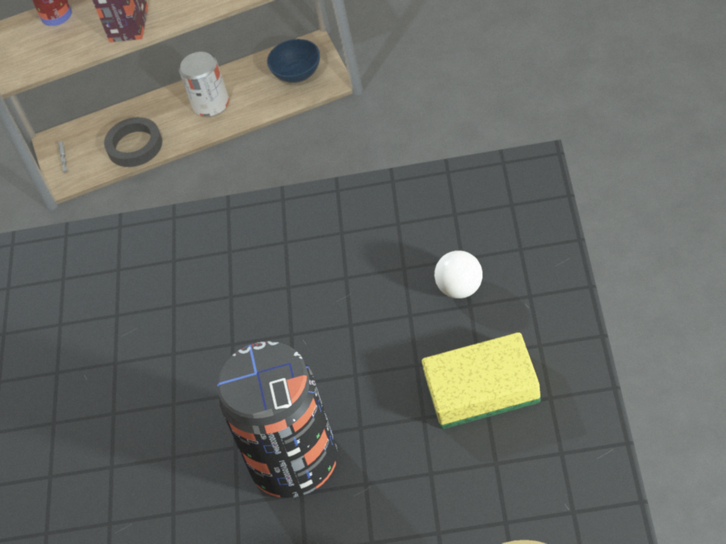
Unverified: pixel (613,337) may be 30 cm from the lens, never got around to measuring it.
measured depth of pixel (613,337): 223.3 cm
